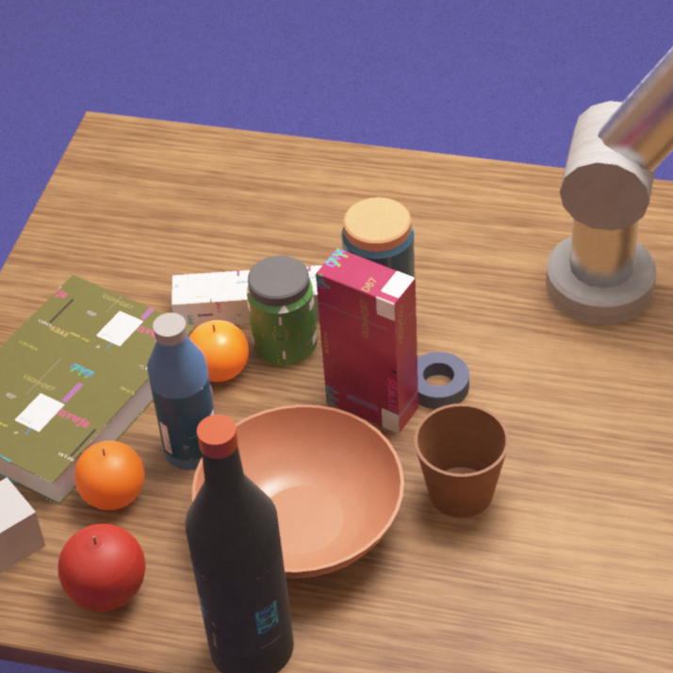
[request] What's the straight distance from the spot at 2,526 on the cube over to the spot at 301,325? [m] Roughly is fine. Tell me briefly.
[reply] Around 0.4 m.
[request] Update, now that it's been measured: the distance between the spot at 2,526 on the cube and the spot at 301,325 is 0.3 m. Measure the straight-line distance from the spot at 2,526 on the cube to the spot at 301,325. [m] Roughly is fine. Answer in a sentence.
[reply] It comes to 0.3 m.
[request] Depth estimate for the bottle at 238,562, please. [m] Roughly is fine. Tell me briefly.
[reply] Depth: 1.1 m.
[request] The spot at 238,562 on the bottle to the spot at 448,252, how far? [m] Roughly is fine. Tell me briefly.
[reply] Straight line: 0.5 m.
